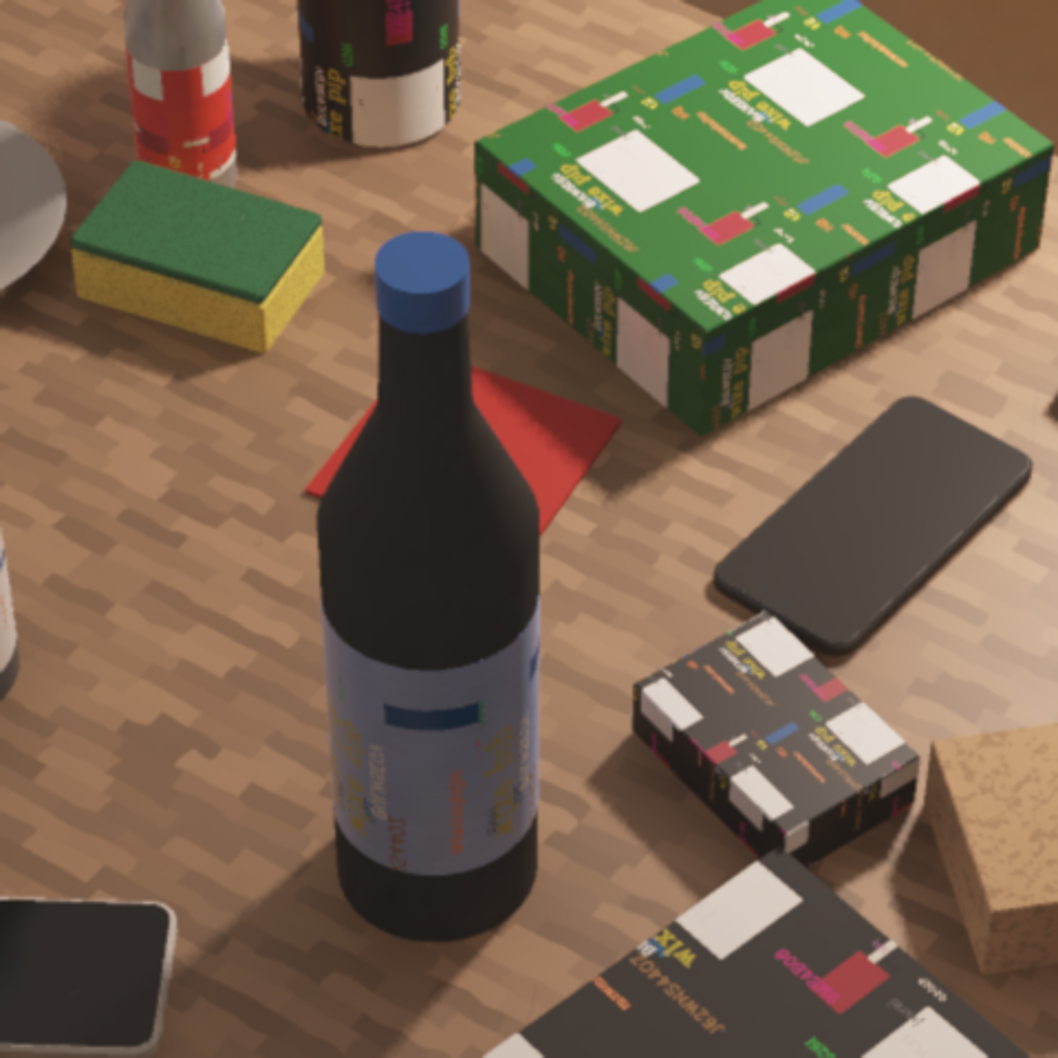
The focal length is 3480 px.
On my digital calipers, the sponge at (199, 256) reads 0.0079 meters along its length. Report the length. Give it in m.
That 0.0079 meters doesn't fit this picture. I'd estimate 0.1 meters.
